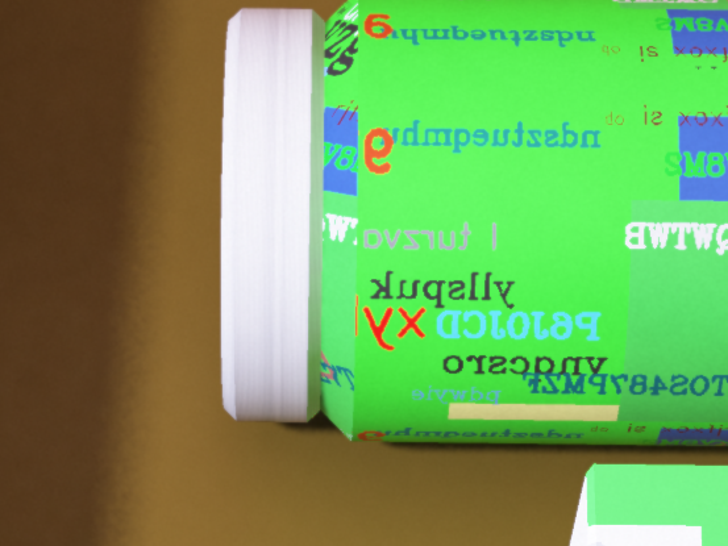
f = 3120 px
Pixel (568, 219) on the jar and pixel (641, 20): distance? 37 mm.
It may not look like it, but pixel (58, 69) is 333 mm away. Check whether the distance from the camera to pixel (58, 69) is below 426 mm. Yes.
